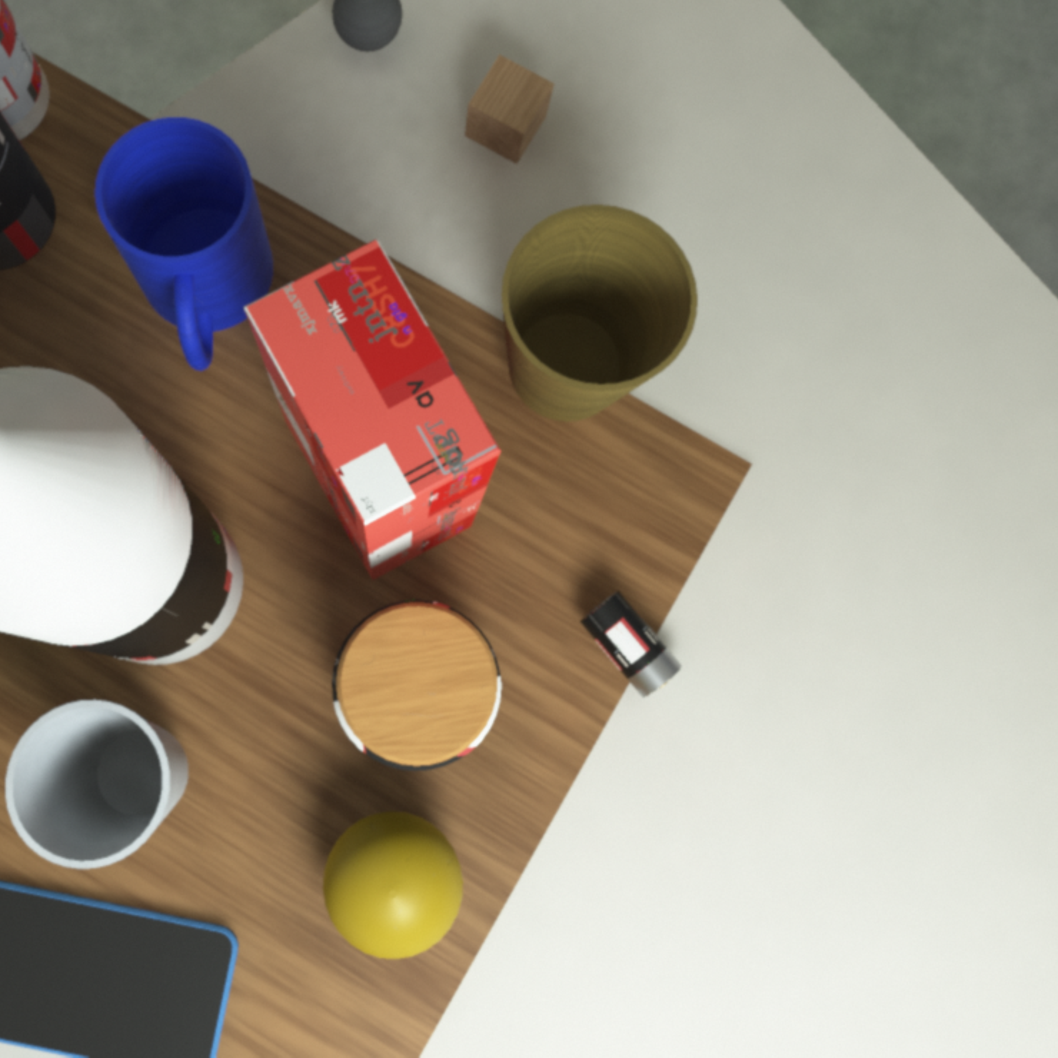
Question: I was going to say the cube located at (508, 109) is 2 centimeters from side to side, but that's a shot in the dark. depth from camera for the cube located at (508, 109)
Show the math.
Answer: Real size ≈ 3.9 cm
Endpoints: (476, 92), (539, 126)
Apparent size = √((539 − 476)² + (126 − 92)²) = 72 px
Focal length ≈ 1140 px
Depth = focal length × real size ÷ apparent size = 1140 × 3.9 ÷ 72 = 61.8 cm
